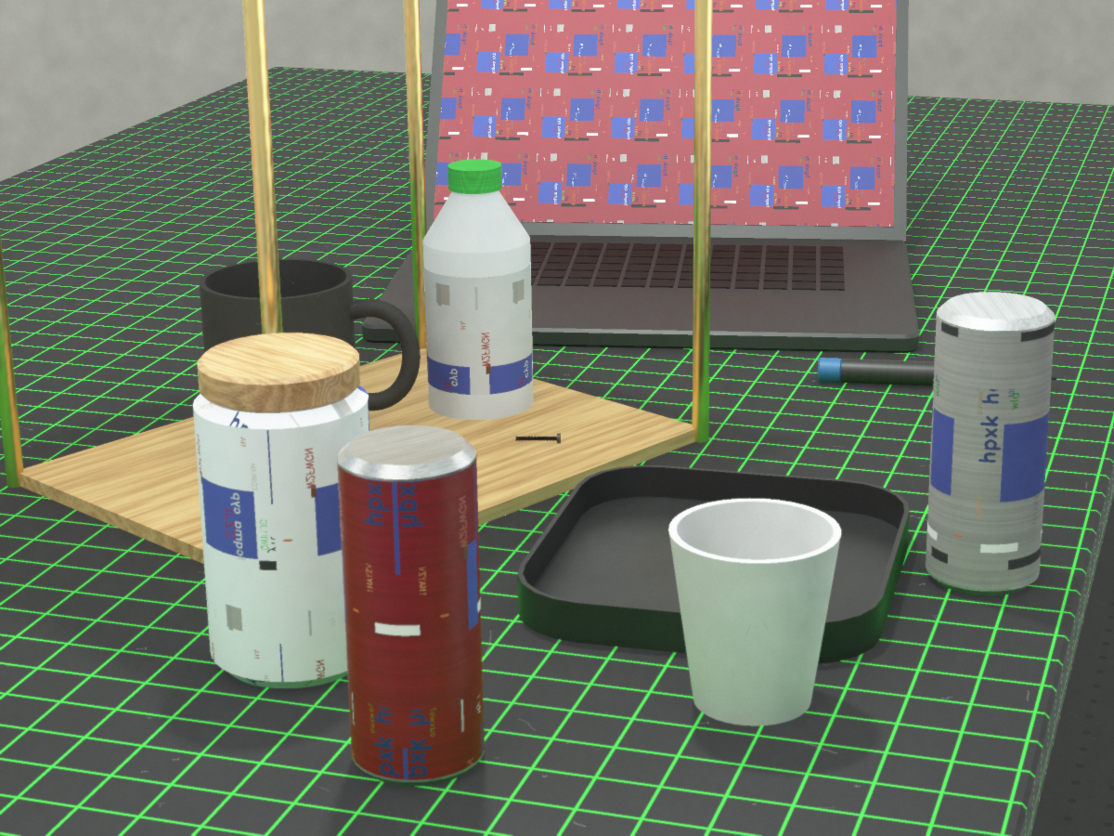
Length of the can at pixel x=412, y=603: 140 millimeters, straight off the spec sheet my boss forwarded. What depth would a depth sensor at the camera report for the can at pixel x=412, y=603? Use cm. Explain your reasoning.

Physical size = 14.0 cm (given)
Endpoints: (406, 425), (415, 785)
Size in pixels = √((415 - 406)² + (785 - 425)²) = 360 px
Focal length ≈ 2240 px
Distance = focal length × physical size / size in pixels = 2240 × 14.0 / 360 = 87.1 cm
